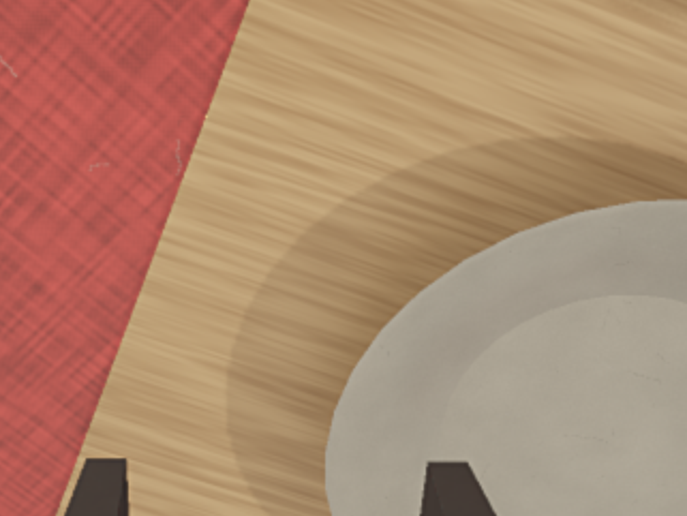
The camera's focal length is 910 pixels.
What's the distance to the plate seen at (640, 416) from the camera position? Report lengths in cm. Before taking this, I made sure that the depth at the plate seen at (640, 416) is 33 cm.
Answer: 33 cm
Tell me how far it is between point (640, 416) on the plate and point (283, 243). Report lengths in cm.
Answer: roughly 13.9 cm
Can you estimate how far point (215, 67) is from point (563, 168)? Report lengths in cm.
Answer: roughly 11 cm
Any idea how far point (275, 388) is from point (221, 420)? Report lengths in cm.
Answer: roughly 2.4 cm
